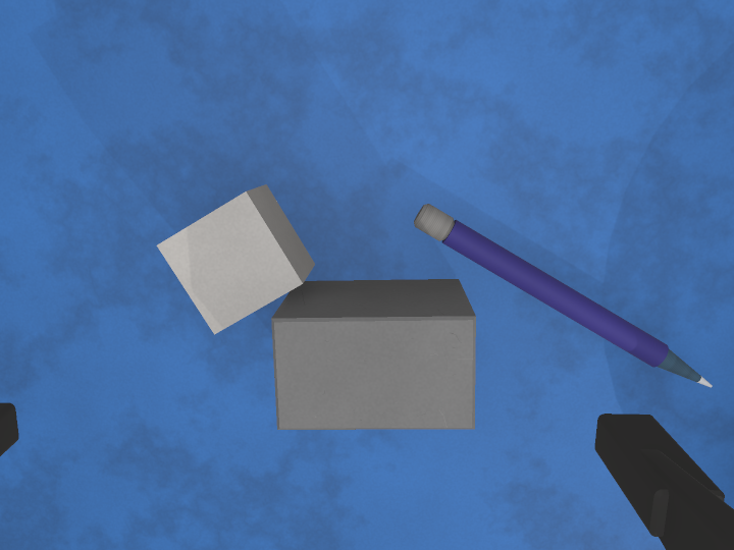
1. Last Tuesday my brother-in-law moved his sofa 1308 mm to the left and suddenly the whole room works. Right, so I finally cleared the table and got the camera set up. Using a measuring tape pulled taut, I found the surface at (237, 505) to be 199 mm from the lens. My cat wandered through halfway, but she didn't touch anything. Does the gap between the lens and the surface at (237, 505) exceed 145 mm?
Yes
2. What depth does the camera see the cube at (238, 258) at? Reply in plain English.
Depth: 158 mm.
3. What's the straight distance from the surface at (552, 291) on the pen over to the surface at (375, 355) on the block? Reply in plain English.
It comes to 57 mm.
